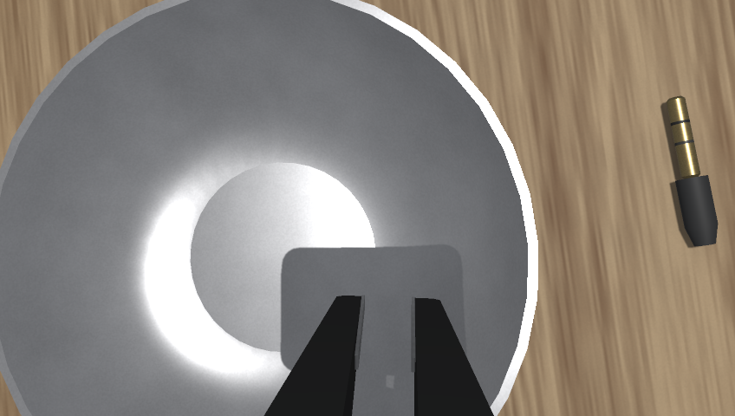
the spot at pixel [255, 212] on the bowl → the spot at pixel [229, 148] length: 27 millimeters
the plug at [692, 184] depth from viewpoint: 215 millimeters
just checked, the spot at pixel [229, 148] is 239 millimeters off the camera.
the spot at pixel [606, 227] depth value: 228 millimeters
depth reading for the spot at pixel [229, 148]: 239 millimeters
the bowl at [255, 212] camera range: 238 millimeters
